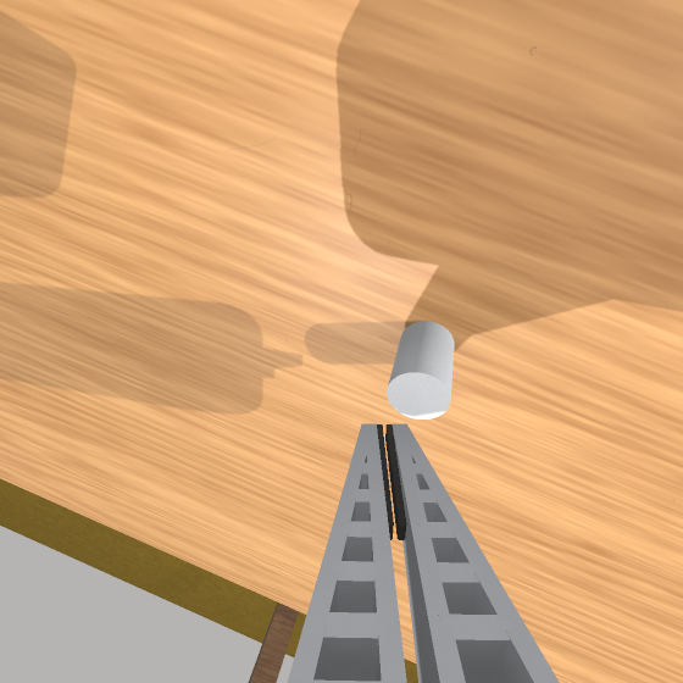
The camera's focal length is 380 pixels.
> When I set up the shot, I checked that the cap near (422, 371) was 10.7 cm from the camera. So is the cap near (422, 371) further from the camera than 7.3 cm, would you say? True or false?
True.
